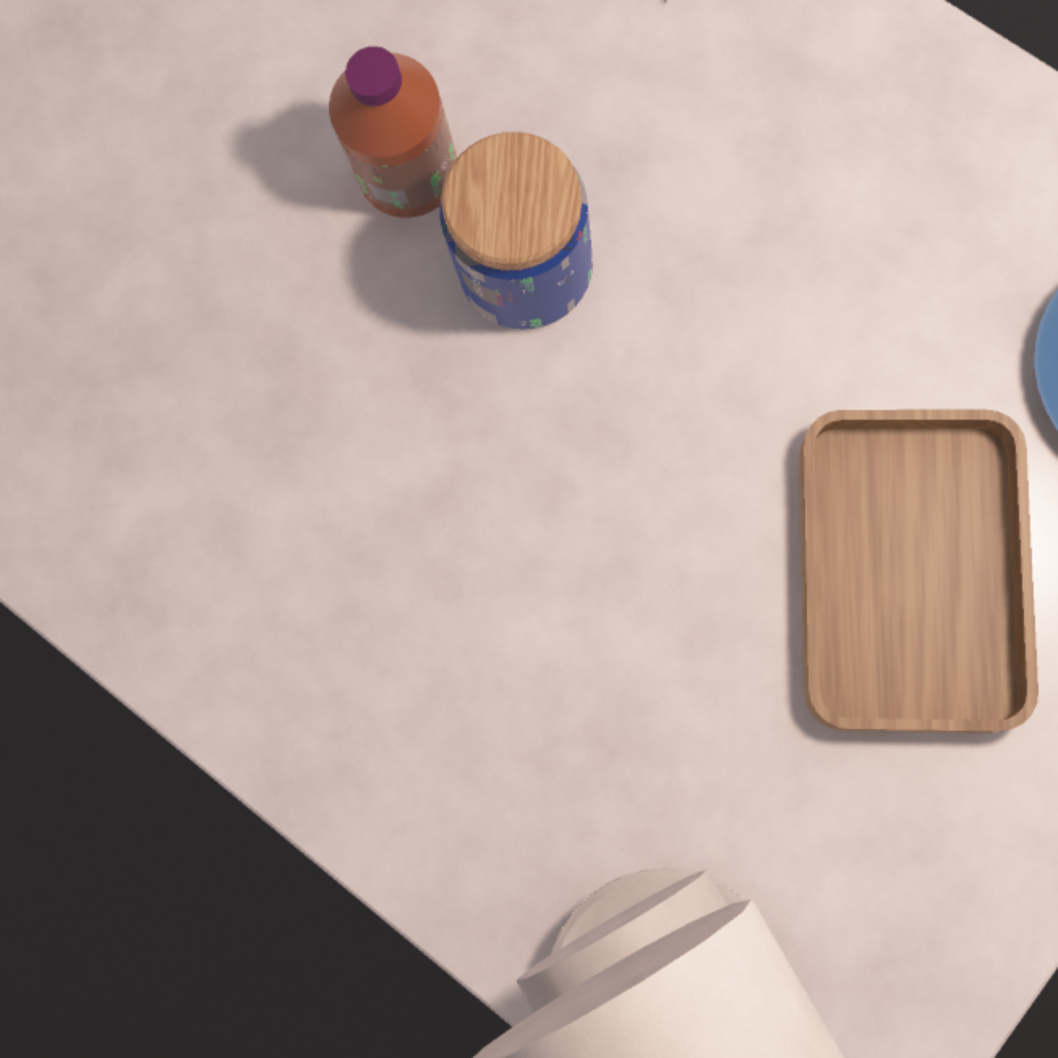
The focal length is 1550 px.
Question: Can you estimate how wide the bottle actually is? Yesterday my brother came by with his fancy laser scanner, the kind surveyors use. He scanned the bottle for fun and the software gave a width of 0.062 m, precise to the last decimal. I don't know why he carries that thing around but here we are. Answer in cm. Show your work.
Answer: True size = 6.2 cm (as stated)
No estimate is needed, so the answer is 6.2 cm.
